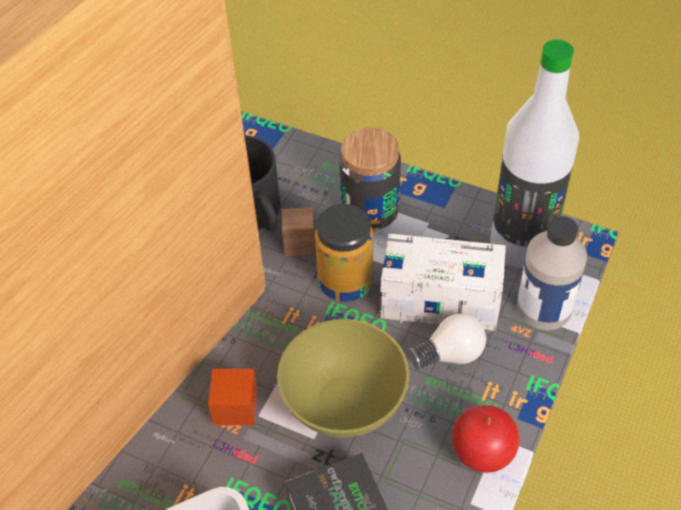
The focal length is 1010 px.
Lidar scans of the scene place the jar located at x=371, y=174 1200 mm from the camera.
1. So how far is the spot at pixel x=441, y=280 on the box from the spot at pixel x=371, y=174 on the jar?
158 mm
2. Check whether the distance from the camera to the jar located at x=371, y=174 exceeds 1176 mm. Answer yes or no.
yes
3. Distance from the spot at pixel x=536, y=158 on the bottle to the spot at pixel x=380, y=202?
223 mm
